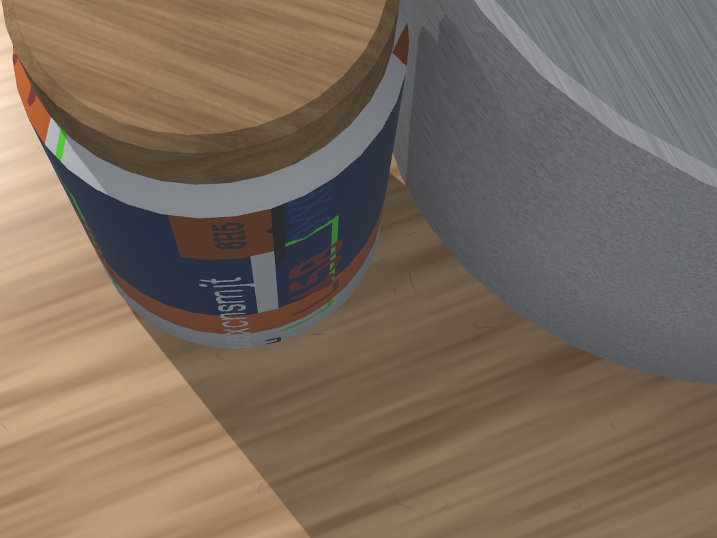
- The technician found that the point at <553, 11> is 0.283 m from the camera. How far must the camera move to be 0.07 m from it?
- 0.213 m
